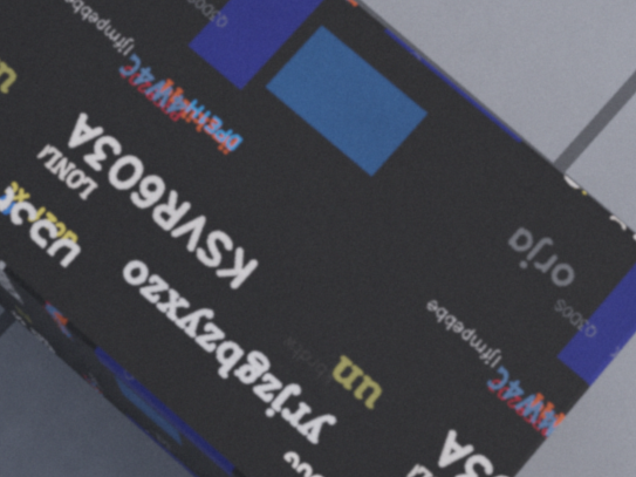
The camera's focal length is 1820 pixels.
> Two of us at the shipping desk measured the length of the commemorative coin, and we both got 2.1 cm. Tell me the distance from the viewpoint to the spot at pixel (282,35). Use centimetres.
25.8
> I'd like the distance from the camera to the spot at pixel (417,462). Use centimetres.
24.6
